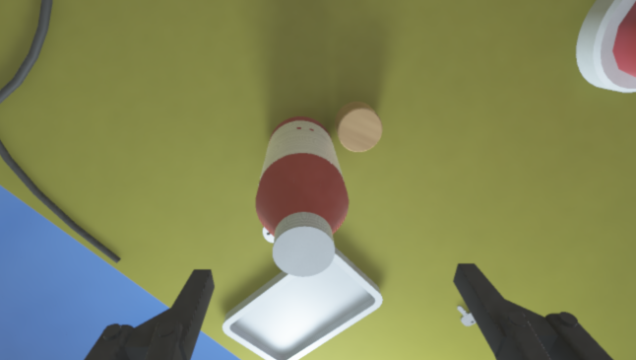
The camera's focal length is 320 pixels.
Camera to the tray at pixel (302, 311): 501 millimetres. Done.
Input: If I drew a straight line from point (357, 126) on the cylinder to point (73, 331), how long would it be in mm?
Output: 2029 millimetres.
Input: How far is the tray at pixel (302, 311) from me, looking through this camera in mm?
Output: 501 millimetres.
